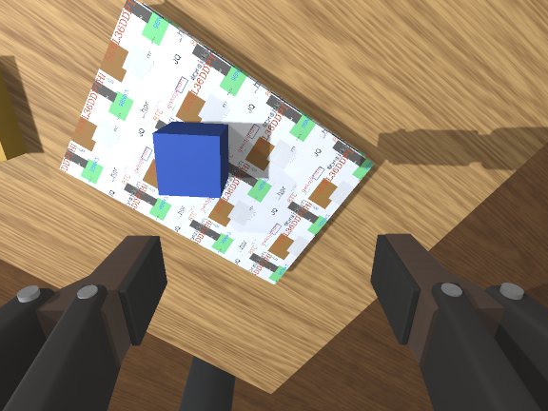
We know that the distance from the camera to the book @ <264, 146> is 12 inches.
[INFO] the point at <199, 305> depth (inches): 16.9
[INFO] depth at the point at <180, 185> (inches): 10.4
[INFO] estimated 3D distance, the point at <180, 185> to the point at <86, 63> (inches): 6.5
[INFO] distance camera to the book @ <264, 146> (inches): 12
